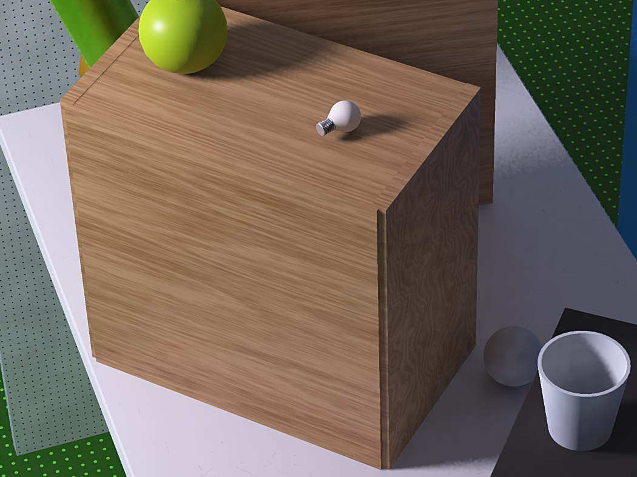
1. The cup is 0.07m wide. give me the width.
0.07m.
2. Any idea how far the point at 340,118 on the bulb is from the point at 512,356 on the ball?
0.33m.
